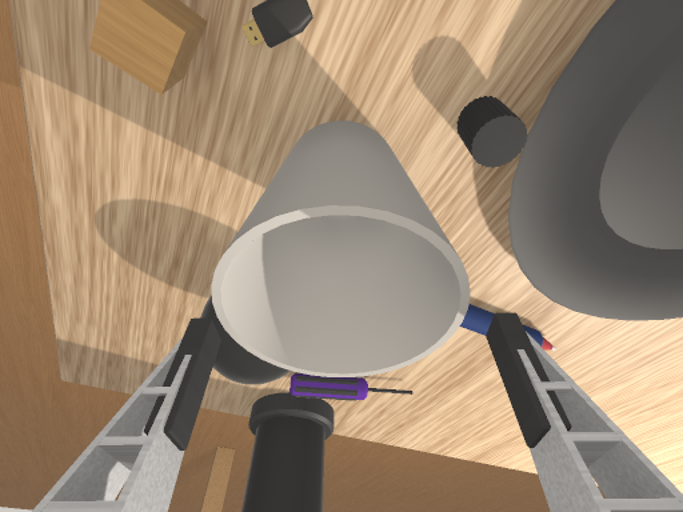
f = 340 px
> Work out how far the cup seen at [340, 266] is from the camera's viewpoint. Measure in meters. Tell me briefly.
It's about 0.18 m away.
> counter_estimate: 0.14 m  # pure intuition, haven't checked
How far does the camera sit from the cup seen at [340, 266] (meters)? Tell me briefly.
Its depth is about 0.18 m.
